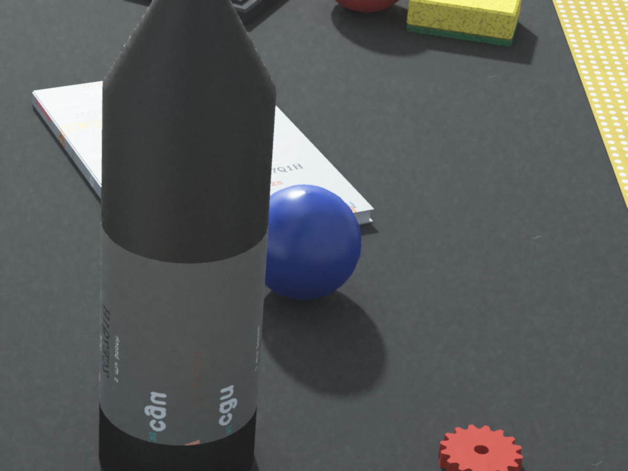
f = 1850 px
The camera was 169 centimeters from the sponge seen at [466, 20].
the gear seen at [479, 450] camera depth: 116 centimeters
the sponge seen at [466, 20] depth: 169 centimeters
